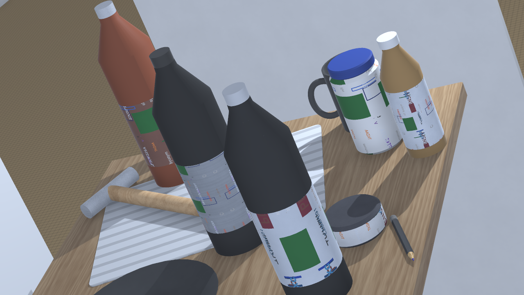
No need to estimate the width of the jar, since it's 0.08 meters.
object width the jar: 0.08 meters
